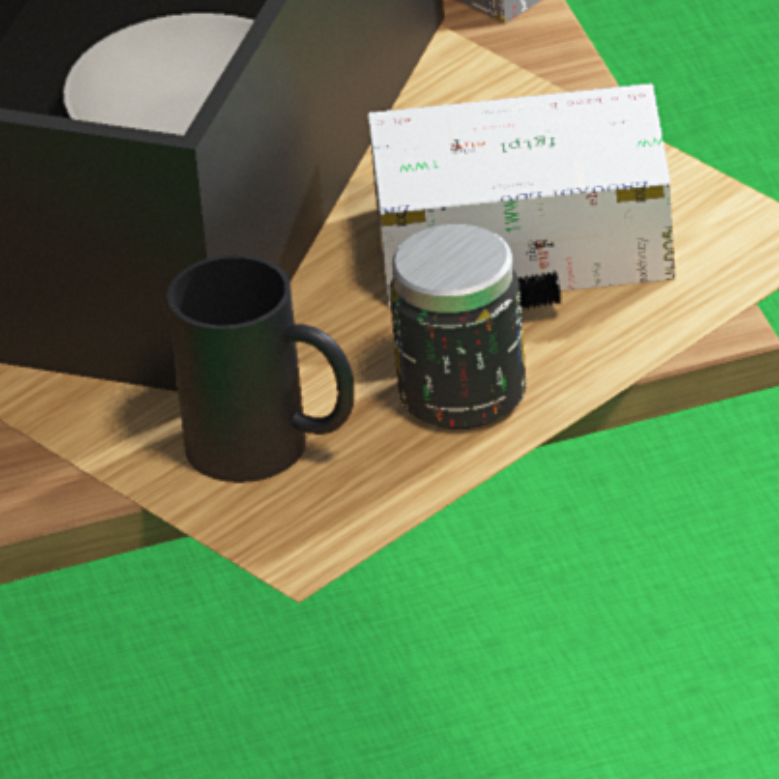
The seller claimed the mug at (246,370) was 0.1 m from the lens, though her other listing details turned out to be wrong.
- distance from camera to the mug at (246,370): 3.94 m.
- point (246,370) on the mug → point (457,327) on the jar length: 0.12 m.
